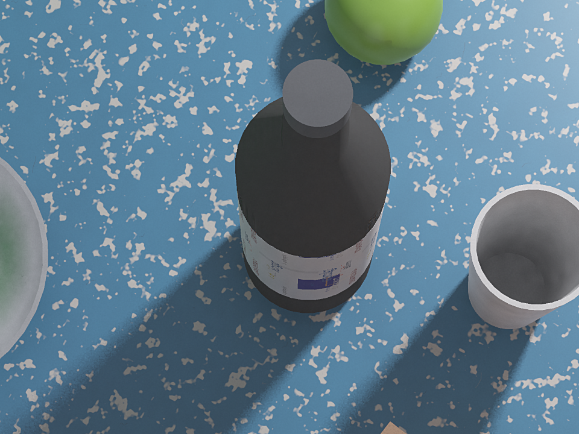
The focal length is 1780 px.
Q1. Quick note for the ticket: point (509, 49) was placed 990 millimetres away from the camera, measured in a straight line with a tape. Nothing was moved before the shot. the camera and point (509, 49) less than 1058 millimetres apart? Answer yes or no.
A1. yes

